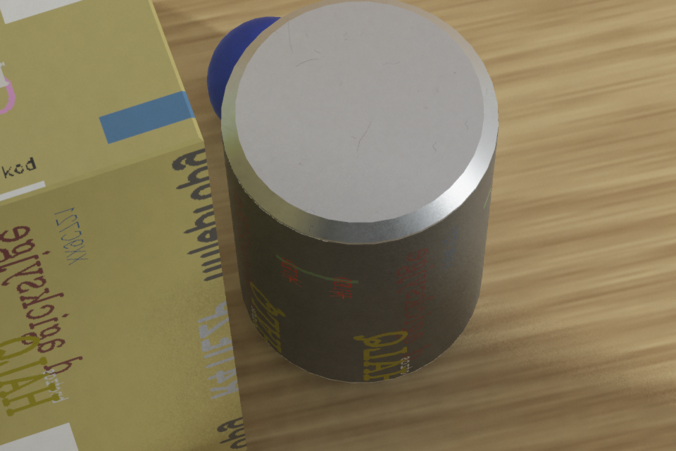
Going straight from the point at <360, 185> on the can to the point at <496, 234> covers 0.123m.
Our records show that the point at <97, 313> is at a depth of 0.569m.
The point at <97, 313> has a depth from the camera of 0.569m.
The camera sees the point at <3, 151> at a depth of 0.507m.
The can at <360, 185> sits 0.619m from the camera.
